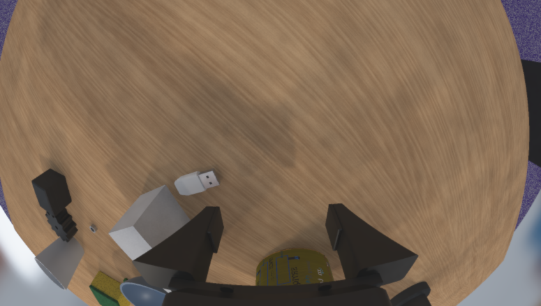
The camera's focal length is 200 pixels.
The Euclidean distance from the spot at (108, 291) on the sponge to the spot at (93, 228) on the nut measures 0.135 meters.
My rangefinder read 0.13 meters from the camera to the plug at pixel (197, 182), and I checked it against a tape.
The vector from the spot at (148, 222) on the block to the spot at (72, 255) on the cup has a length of 0.228 meters.
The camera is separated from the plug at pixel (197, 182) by 0.13 meters.
